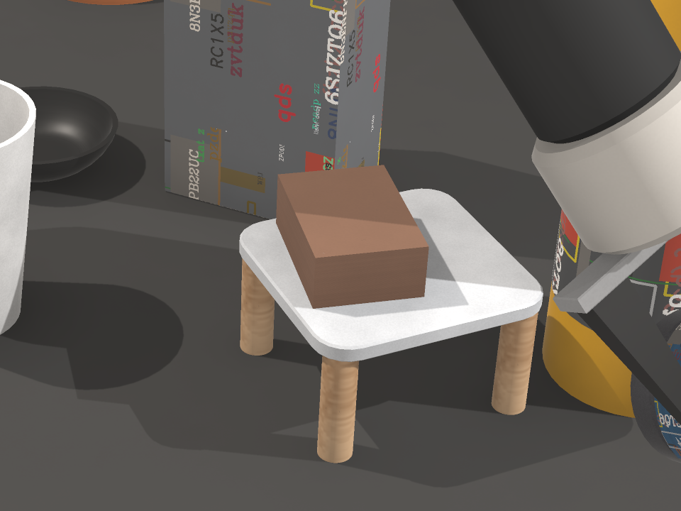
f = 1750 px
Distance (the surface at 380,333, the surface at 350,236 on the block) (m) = 0.045
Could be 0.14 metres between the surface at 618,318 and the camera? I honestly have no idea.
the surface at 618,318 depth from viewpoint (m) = 0.562
